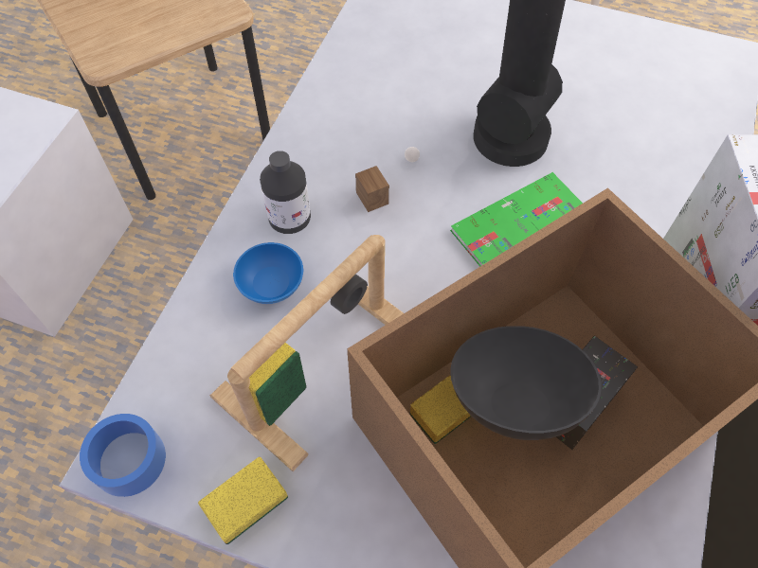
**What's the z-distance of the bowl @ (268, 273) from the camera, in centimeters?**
108.8 centimeters

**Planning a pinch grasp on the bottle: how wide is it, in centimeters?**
6.5 centimeters

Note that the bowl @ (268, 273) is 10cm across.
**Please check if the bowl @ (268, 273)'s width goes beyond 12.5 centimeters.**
no

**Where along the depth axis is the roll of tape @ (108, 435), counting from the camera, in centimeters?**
90.5 centimeters

